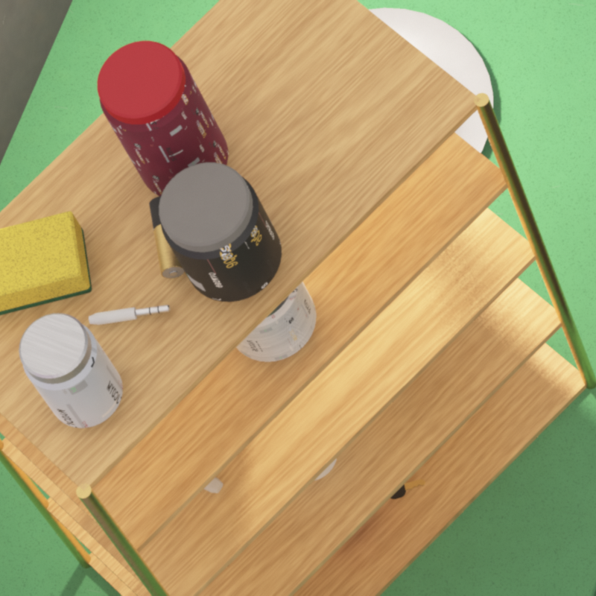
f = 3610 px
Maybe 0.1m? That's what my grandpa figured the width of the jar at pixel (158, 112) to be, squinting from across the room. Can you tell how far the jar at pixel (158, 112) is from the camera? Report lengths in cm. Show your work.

Real size ≈ 7.8 cm
Opposite edges: (117, 135), (200, 92)
Apparent size = √((200 − 117)² + (135 − 92)²) = 93 px
Depth = focal length × real size ÷ apparent size = 3610 × 7.8 ÷ 93 = 302.8 cm
